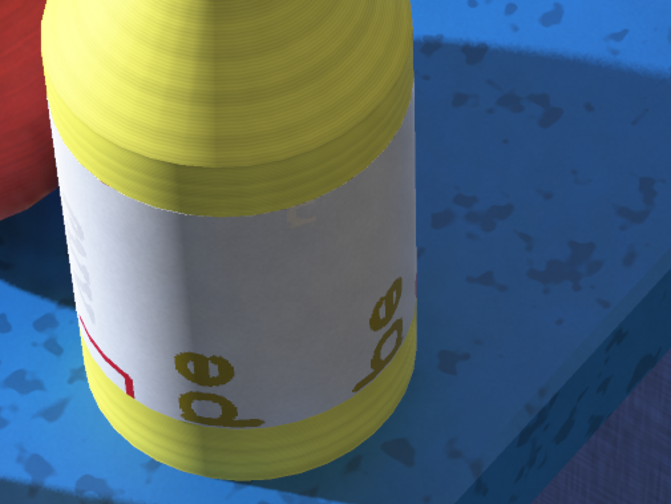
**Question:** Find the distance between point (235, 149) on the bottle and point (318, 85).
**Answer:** ~0.016 m

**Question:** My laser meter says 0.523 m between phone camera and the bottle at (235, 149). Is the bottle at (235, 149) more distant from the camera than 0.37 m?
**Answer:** yep

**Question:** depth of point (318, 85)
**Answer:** ~0.524 m

